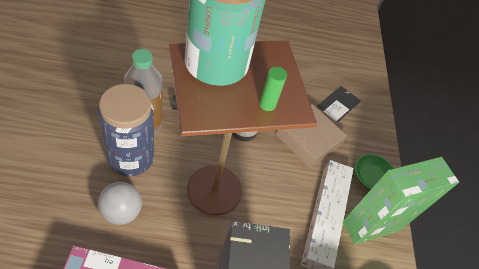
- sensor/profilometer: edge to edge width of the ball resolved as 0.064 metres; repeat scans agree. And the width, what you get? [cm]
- 6.4cm
